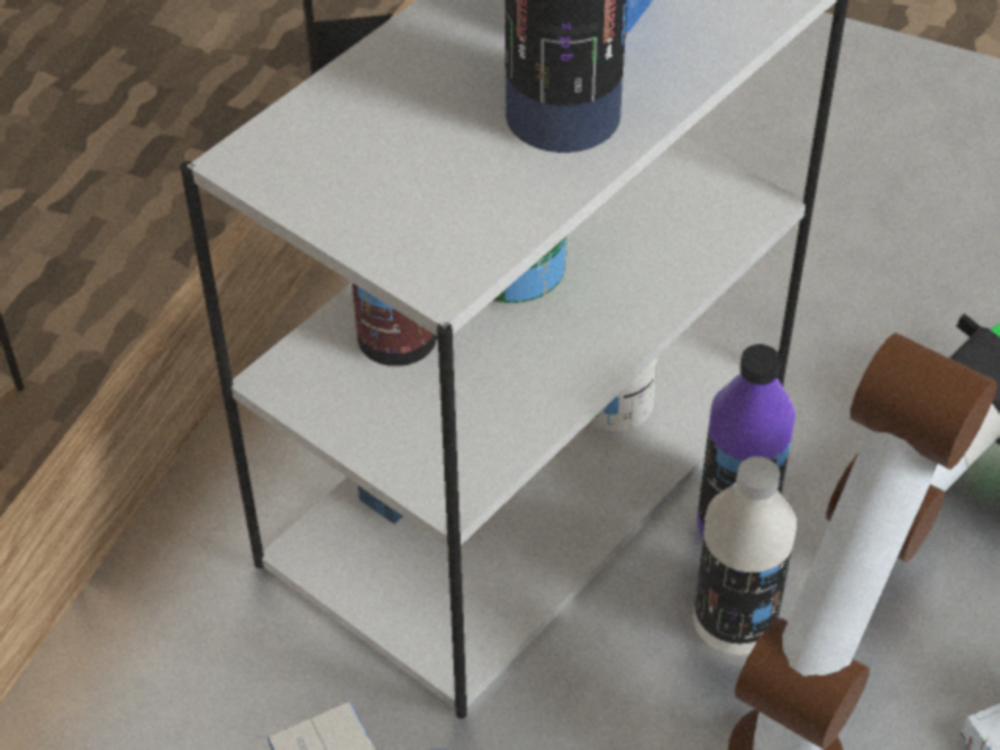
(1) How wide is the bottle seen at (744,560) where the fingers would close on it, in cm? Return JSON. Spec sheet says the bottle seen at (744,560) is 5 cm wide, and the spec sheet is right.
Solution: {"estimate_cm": 5}
